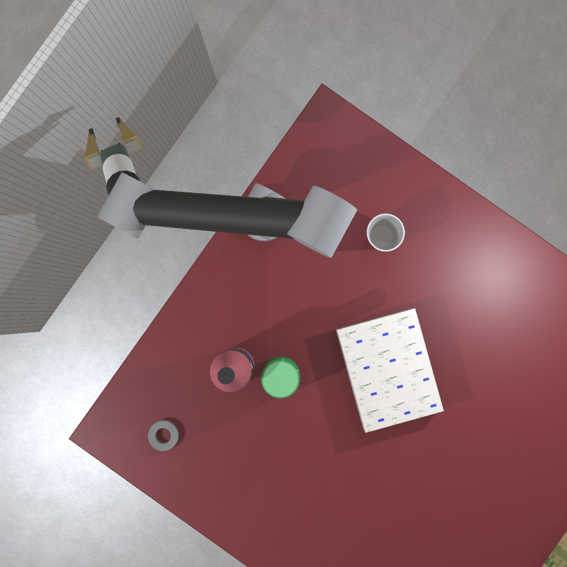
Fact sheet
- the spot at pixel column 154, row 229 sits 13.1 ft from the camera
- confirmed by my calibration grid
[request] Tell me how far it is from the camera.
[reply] 13.1 ft
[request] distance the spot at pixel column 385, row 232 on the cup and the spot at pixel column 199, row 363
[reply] 2.1 ft
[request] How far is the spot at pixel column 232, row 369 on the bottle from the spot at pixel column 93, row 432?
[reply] 2 ft
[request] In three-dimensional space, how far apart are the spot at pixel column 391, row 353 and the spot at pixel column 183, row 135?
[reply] 5.7 ft
